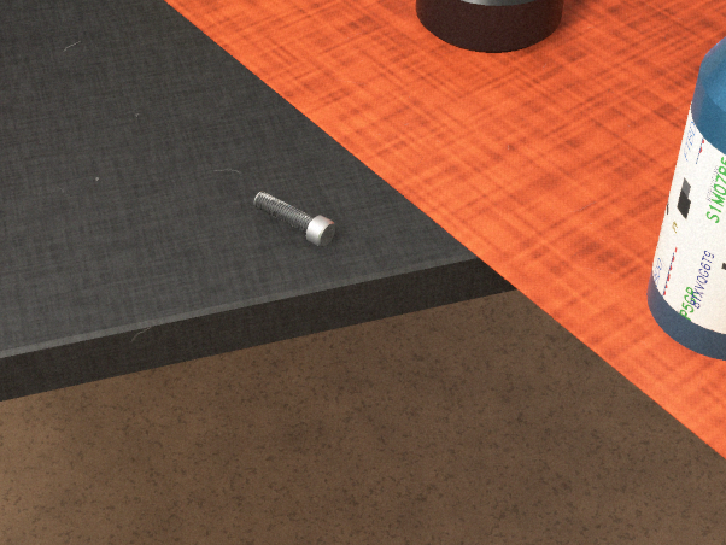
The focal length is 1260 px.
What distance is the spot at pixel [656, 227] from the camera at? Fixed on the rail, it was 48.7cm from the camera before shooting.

48.7cm

